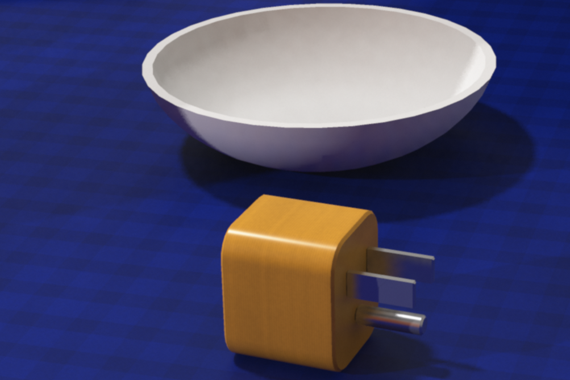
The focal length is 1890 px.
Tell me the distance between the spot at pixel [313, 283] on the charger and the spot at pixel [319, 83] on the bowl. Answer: About 0.174 m
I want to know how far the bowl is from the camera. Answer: About 0.584 m
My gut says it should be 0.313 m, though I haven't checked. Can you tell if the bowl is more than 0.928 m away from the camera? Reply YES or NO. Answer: NO
